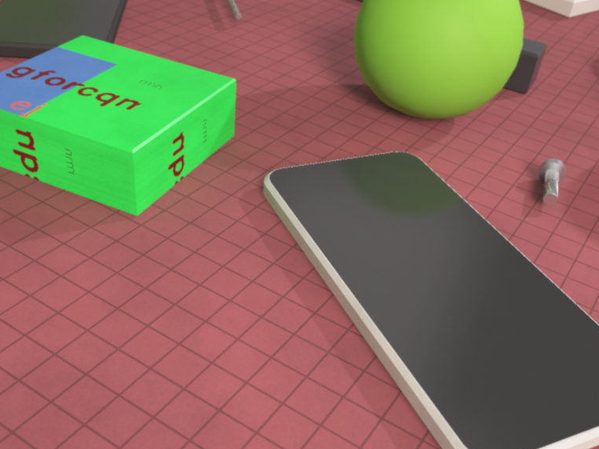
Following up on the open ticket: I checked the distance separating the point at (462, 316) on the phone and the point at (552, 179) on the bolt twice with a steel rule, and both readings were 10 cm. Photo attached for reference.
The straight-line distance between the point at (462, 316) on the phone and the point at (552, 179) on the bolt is 10 cm.
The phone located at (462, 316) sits 20 cm from the camera.
